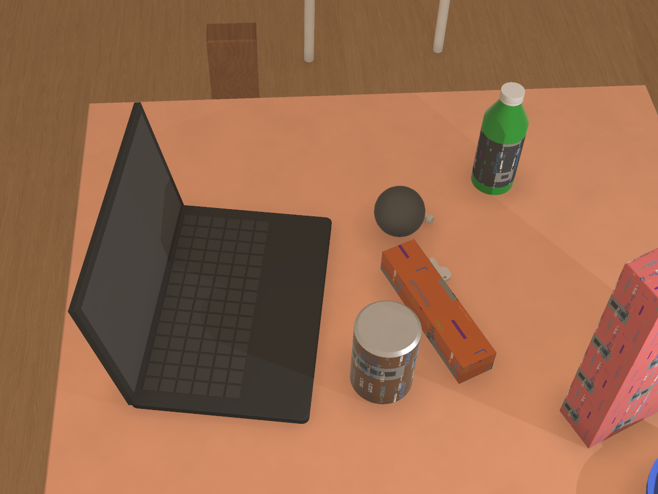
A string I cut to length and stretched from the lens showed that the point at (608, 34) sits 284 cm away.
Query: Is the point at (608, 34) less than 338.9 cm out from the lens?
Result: Yes
